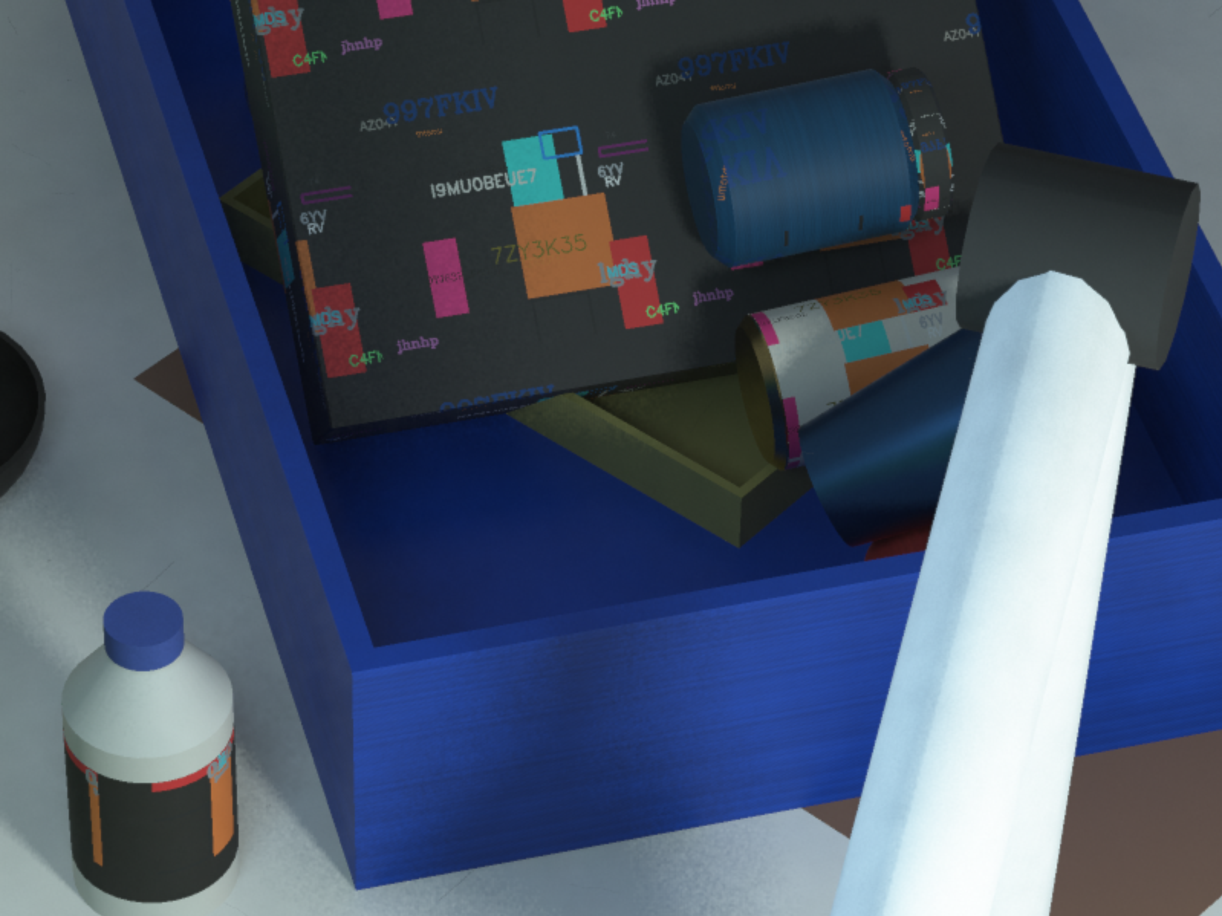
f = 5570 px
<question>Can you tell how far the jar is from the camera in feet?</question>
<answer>Maybe 7.5 ft.</answer>
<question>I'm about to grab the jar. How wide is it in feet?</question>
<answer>Maybe 0.2 ft.</answer>
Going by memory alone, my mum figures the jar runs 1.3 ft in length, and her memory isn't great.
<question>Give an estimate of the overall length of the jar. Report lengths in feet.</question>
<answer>I'd put the jar at 0.4 ft.</answer>
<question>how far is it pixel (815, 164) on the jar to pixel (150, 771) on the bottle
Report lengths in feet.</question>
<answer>They're about 1.3 ft apart.</answer>
